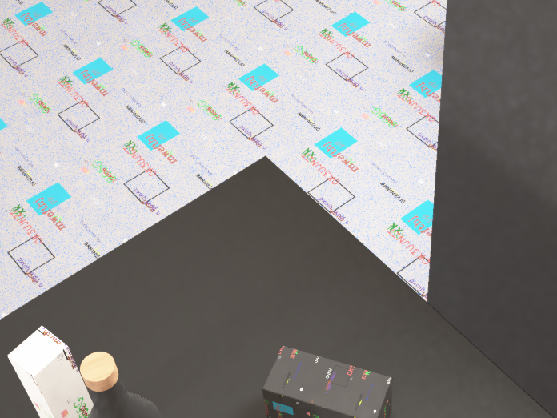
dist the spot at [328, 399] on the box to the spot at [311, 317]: 17.8 centimetres.
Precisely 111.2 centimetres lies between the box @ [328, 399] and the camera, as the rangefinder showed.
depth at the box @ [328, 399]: 111.2 centimetres.
